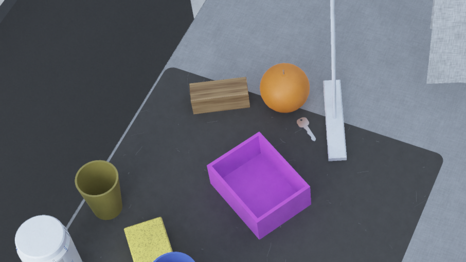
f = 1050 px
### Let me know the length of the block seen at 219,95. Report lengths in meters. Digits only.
0.1

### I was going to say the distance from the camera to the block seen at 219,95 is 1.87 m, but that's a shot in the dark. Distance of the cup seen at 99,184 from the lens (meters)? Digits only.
1.67

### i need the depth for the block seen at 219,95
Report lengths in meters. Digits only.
1.75

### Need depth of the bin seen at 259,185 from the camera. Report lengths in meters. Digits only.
1.7

